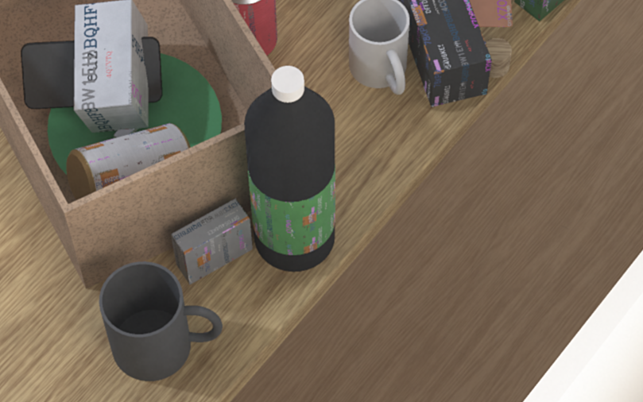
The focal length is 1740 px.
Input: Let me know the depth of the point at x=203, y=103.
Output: 194 cm
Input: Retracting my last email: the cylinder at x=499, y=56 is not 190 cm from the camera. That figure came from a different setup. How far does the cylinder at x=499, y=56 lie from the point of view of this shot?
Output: 195 cm
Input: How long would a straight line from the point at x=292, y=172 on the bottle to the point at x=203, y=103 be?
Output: 30 cm
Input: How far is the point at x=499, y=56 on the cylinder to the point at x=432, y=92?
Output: 9 cm
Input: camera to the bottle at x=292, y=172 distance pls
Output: 167 cm
